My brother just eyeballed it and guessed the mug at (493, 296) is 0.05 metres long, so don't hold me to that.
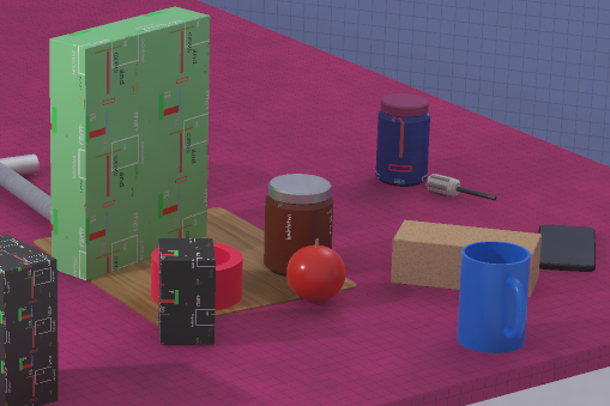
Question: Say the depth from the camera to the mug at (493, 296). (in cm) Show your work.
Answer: Actual size ≈ 12.8 cm
Edge pixels: (489, 352), (496, 241)
Apparent size = √((496 - 489)² + (352 - 241)²) = 111 px
Focal length ≈ 2540 px
Distance from the camera = focal length × actual size / apparent size = 2540 × 12.8 / 111 = 292.9 cm
